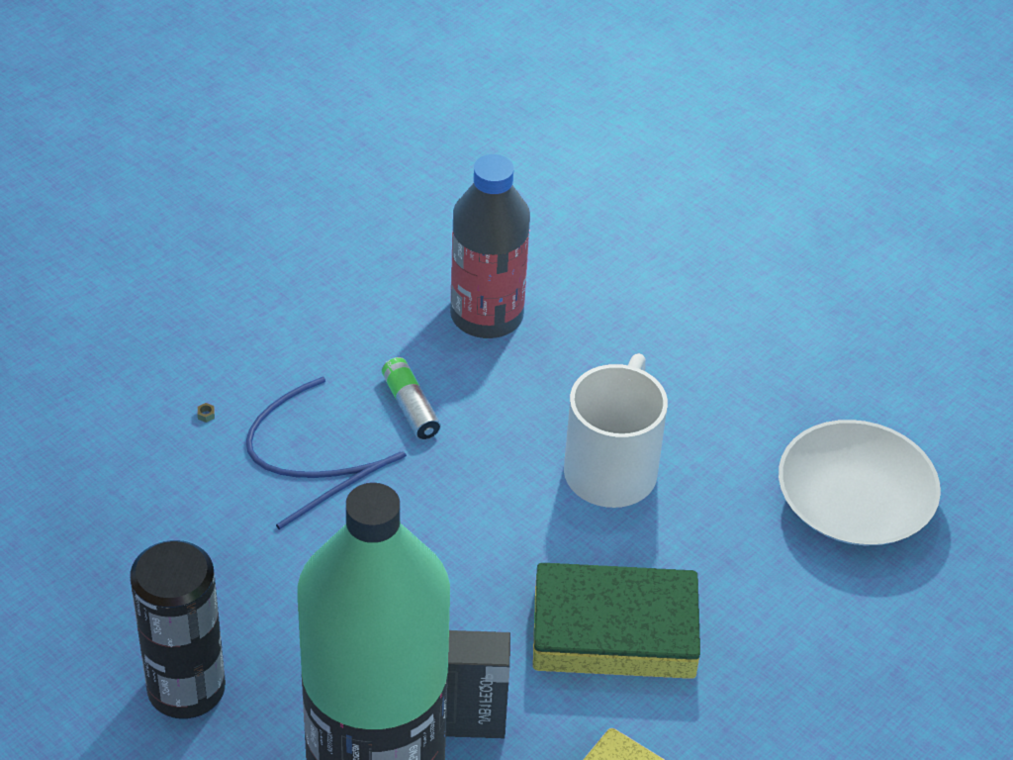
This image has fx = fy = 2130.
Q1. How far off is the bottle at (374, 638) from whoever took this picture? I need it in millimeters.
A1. 1194

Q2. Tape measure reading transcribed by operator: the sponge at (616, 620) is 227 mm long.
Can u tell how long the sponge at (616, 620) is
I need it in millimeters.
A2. 227

